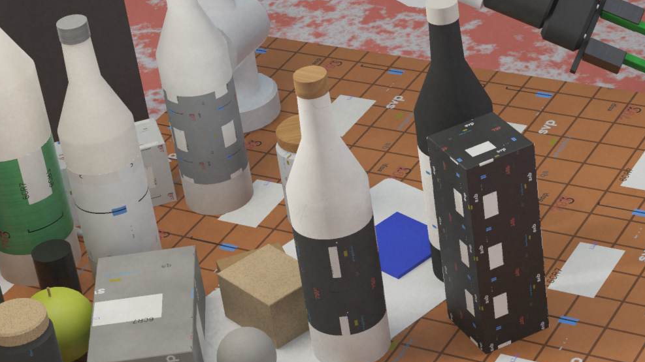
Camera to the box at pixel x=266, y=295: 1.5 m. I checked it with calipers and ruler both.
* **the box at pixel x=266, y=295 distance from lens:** 1.5 m
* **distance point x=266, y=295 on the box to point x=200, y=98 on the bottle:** 0.2 m
